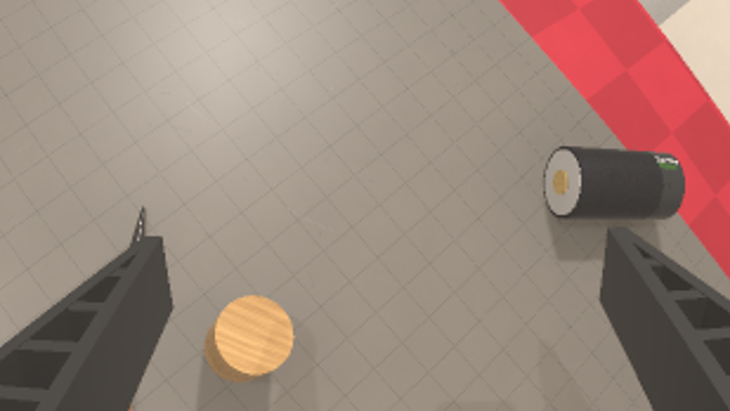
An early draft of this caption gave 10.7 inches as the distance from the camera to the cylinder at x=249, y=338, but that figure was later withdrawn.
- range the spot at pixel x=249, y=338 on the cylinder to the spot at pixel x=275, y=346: 0.4 inches
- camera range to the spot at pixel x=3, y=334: 9.8 inches
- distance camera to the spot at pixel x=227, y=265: 11.2 inches
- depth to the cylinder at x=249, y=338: 9.4 inches
